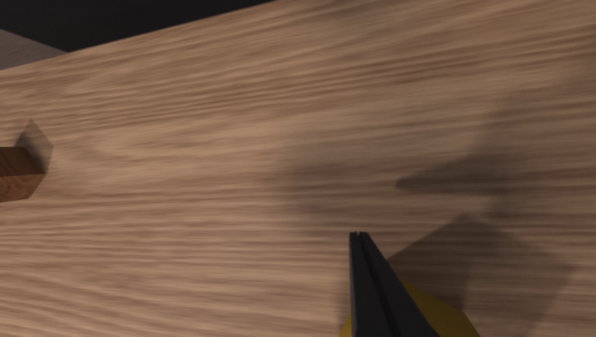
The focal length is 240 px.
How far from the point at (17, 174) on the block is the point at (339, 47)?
It comes to 0.23 meters.
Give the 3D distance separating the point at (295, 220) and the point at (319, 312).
I'd say 0.054 meters.
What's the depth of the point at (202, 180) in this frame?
Maybe 0.148 meters.
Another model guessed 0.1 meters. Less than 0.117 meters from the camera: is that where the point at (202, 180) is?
No.
